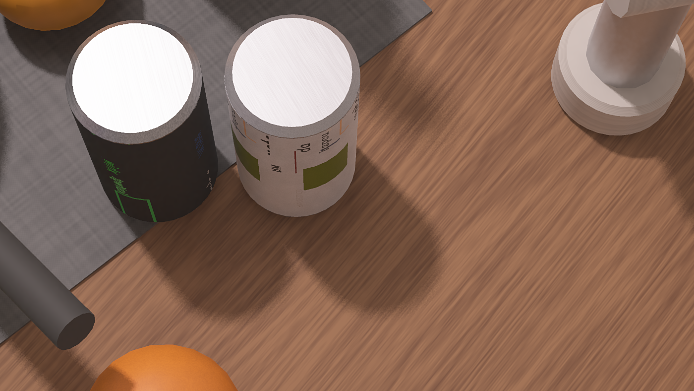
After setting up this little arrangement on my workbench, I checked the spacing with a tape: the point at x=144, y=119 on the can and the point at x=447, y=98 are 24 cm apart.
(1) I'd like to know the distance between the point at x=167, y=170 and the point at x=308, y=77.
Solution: 10.3 cm
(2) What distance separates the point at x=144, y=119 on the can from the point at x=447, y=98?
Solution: 24 cm
